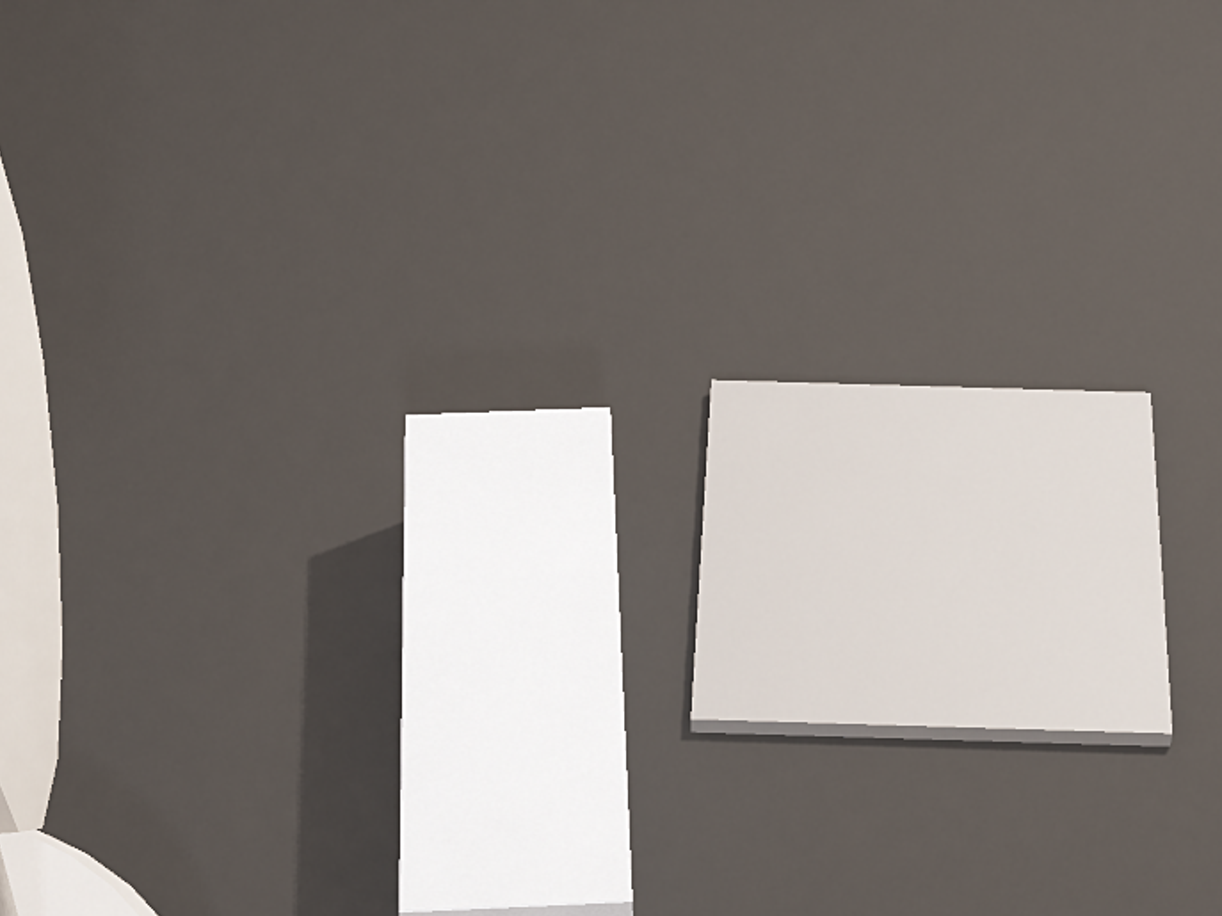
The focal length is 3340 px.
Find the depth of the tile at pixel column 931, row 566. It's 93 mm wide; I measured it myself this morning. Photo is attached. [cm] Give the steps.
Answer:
True size = 9.3 cm (your figure)
Endpoints: (702, 556), (1160, 569)
Size in pixels = sqrt((1160 - 702)^2 + (569 - 556)^2) = 458 px
Depth = focal length * true size / size in pixels = 3340 * 9.3 / 458 = 67.8 cm
